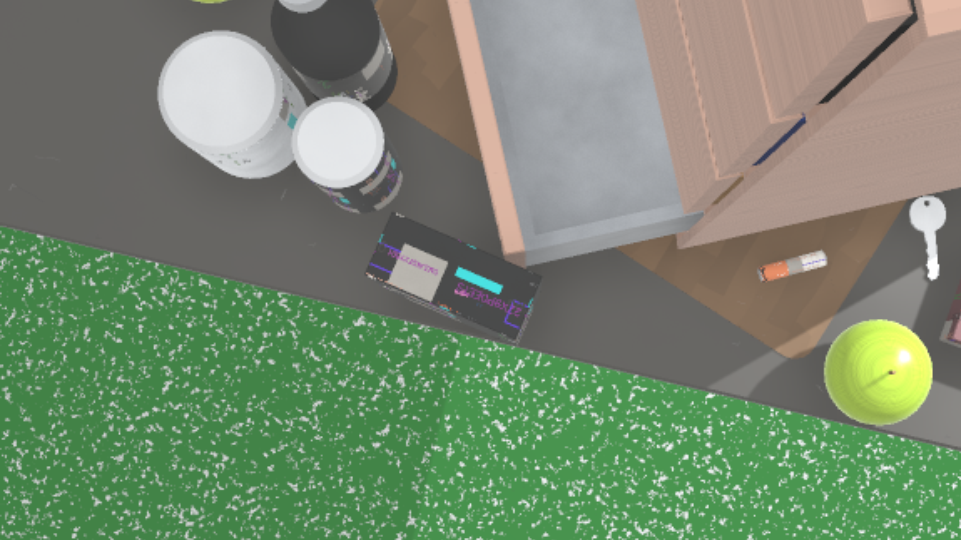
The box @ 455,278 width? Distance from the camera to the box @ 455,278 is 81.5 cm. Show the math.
Distance from the camera ≈ 81.5 cm (as stated)
Edges: (440, 311), (468, 245)
Size in pixels = √((468 - 440)² + (311 - 245)²) = 72 px
Focal length ≈ 1440 px
Physical size = distance from the camera · size in pixels / focal length = 81.5 · 72 / 1440 = 4.1 cm
